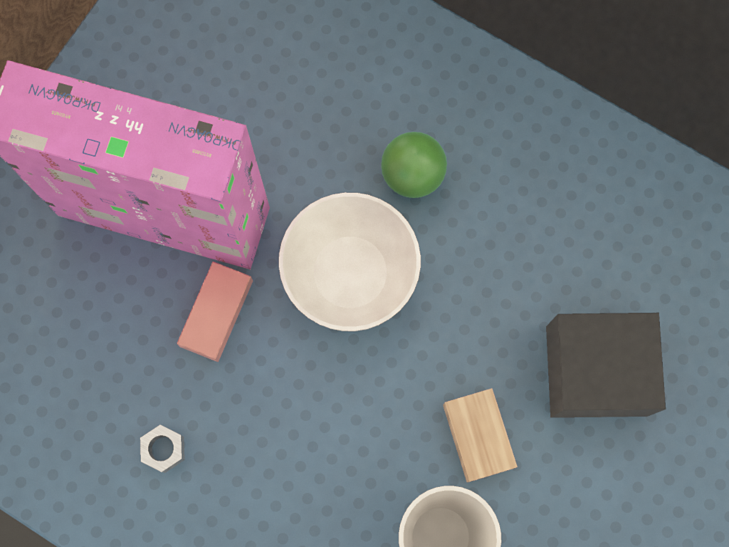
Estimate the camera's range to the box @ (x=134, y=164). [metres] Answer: approx. 0.756 m
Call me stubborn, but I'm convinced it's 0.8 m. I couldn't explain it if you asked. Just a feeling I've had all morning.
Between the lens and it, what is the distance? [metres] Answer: approx. 0.756 m
